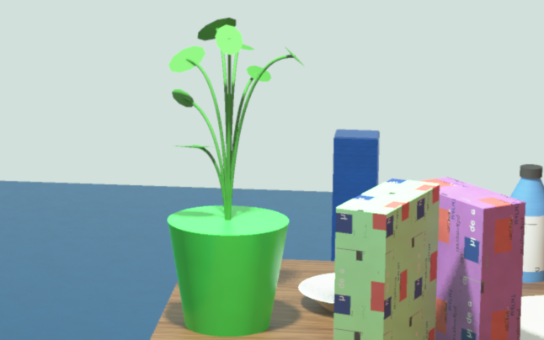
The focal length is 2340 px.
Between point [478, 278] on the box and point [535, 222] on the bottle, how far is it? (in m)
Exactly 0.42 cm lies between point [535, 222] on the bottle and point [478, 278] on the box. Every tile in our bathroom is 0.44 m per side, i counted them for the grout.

About 0.42 m, going by the photo. Is 0.42 cm a typo?

